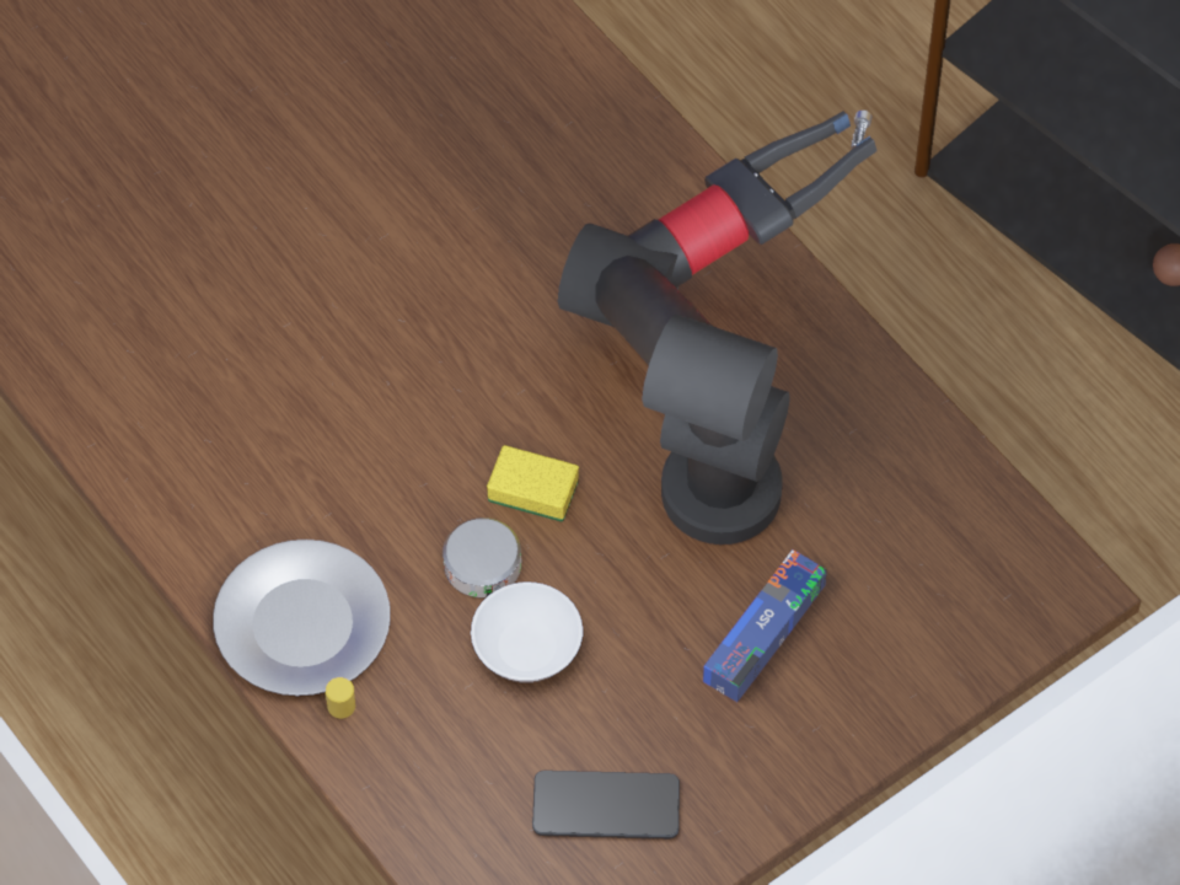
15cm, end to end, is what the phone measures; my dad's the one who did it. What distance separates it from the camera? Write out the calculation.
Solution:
Physical size ≈ 15.0 cm (given)
Edges: (534, 802), (679, 806)
Apparent size = √((679 − 534)² + (806 − 802)²) = 145 px
Focal length ≈ 3820 px
Distance from the camera = focal length × physical size / apparent size = 3820 × 15.0 / 145 = 395.2 cm
